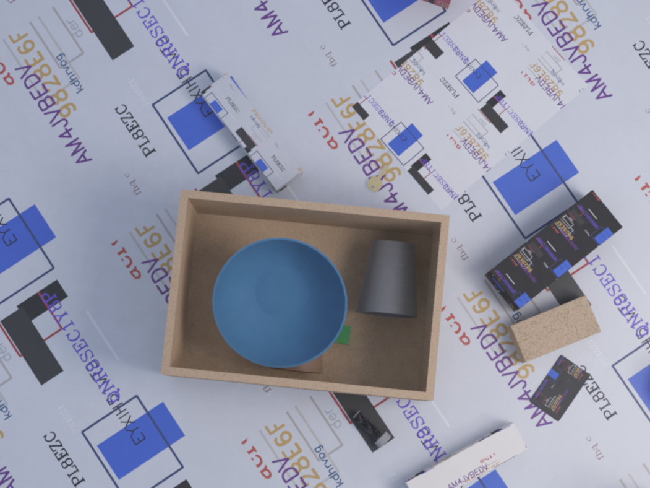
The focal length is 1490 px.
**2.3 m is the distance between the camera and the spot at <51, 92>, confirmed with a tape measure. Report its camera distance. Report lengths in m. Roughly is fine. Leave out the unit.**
2.3

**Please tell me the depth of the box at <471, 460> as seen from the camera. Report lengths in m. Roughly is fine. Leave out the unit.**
2.2

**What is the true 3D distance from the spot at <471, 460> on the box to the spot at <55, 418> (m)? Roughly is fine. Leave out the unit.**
0.6

